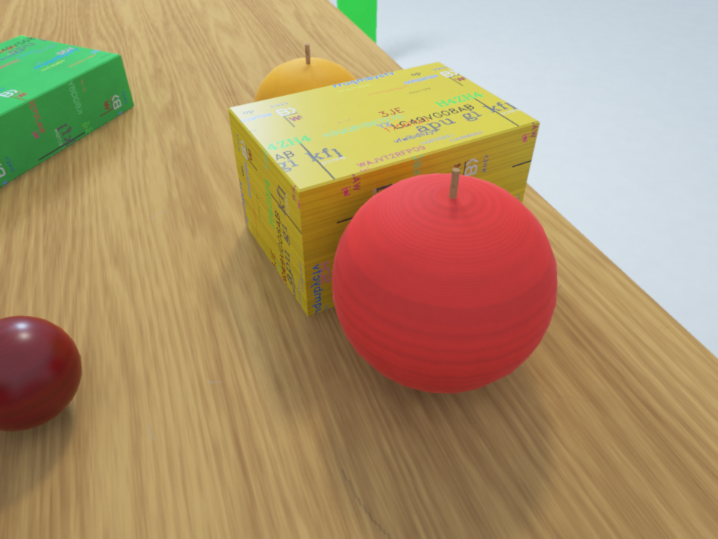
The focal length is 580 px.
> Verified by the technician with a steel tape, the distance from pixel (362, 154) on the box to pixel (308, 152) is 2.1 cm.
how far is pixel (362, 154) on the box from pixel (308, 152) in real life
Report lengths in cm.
2.1 cm.
